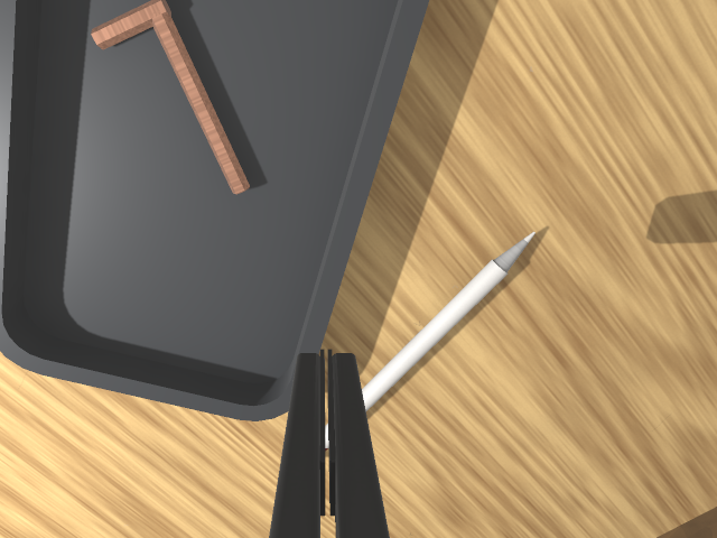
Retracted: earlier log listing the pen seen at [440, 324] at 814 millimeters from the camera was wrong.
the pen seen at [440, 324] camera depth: 205 millimeters
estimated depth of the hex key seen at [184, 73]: 165 millimeters
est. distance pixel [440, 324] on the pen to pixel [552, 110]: 84 millimeters
